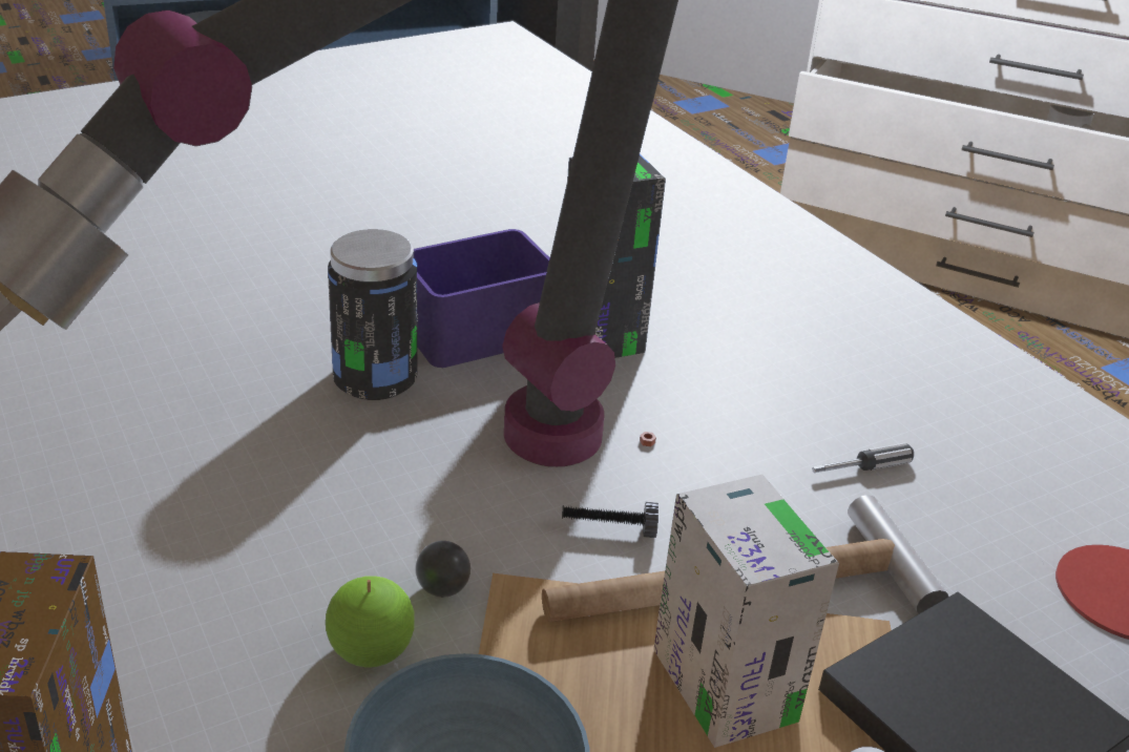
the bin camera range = 118 cm
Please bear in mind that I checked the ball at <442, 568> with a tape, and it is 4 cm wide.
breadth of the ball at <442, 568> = 4 cm
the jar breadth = 8 cm
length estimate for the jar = 16 cm
